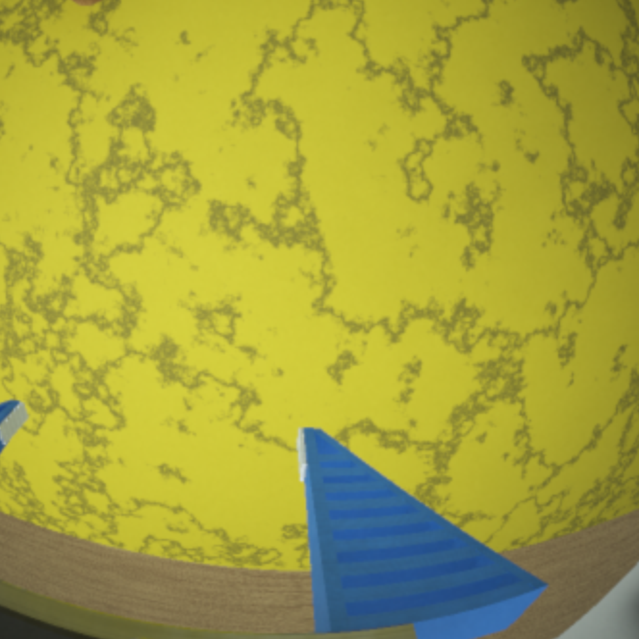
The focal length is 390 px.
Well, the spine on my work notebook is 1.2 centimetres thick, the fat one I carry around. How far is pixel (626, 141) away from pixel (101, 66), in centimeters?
32.9
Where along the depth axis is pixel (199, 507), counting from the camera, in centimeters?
25.9
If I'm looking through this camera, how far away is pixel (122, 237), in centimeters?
18
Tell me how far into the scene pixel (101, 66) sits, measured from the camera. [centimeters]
14.4
